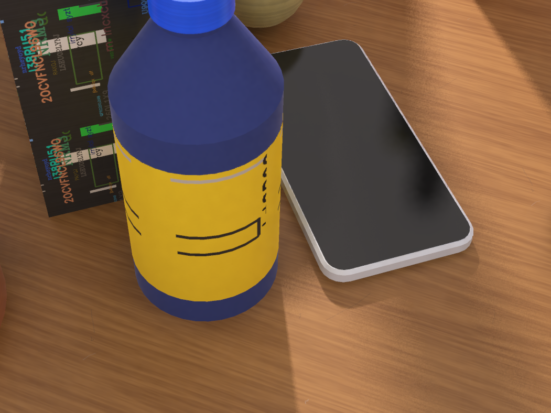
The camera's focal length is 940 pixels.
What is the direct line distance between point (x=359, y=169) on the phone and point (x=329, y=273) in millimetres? 65mm
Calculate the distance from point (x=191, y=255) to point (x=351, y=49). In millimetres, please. 197mm
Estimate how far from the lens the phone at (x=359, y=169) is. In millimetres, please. 460mm
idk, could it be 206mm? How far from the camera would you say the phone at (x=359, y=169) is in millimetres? 460mm
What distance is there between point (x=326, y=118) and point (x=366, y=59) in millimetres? 53mm
